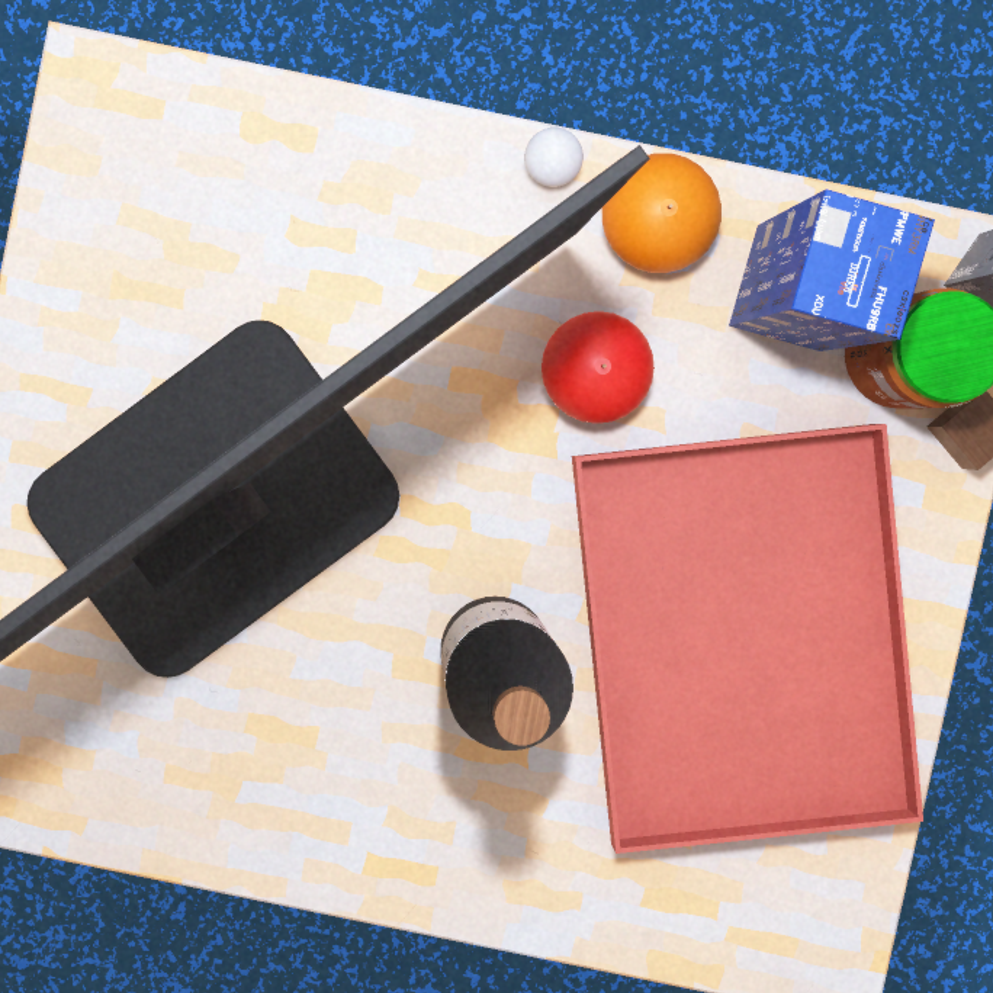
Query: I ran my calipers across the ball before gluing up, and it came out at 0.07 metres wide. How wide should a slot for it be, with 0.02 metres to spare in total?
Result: 0.09 metres
